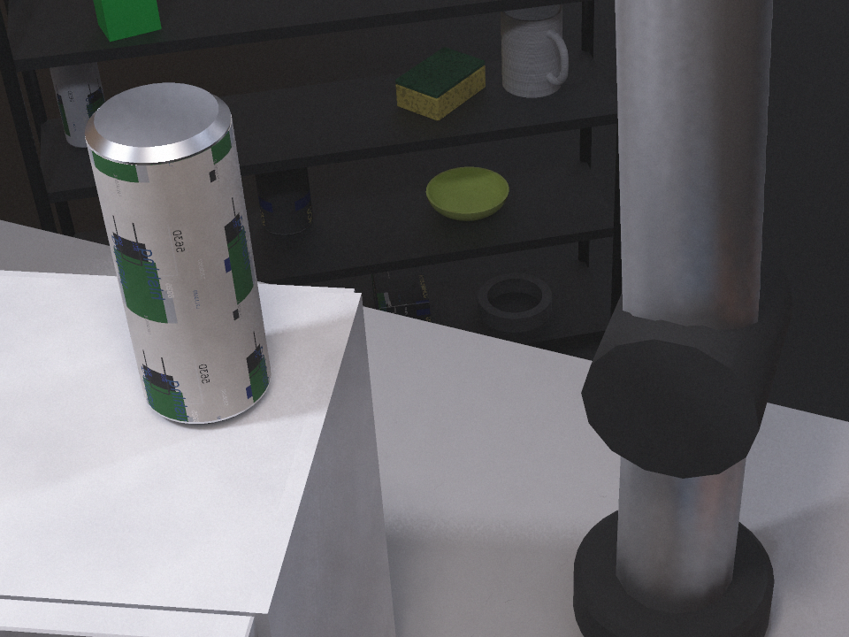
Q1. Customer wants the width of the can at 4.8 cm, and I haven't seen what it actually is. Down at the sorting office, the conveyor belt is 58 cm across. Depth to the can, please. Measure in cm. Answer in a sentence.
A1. The camera is separated from the can by 55.7 cm.

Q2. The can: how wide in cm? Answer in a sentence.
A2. Width-wise, the can comes in at 5.2 cm.

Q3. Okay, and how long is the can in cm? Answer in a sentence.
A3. The span of the can along its longest direction is 13.9 cm.

